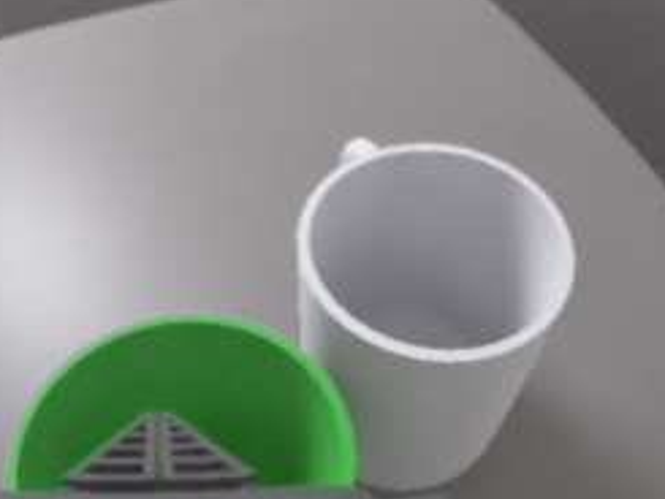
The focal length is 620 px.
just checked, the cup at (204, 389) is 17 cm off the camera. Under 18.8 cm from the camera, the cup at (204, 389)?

Yes

